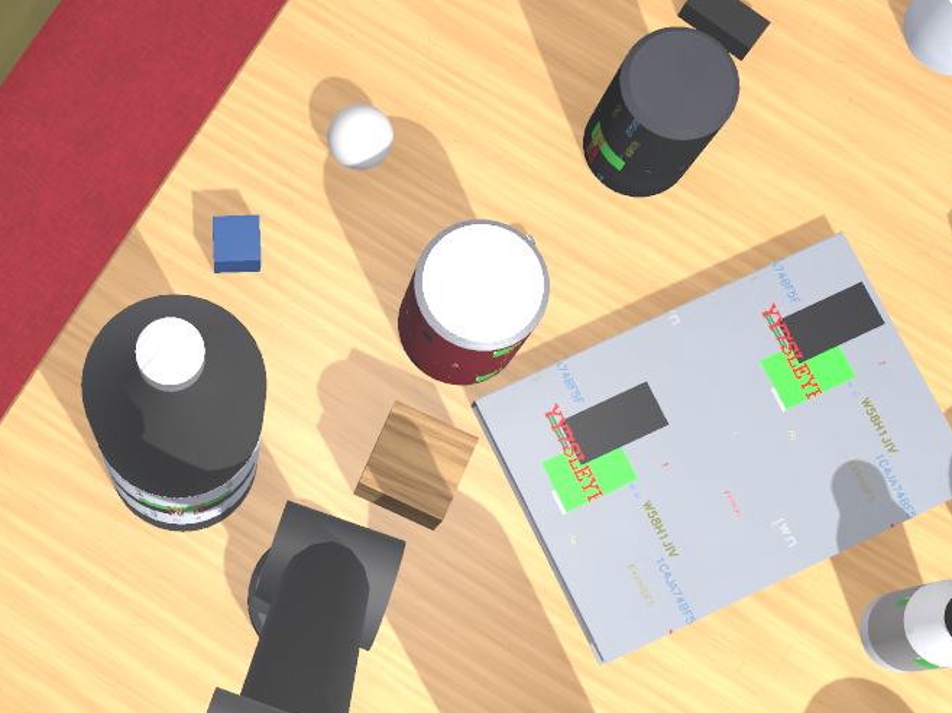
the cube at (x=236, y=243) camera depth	45.1 in
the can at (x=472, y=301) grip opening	2.8 in
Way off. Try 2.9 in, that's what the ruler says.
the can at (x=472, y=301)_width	2.9 in
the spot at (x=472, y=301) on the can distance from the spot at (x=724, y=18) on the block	11.4 in
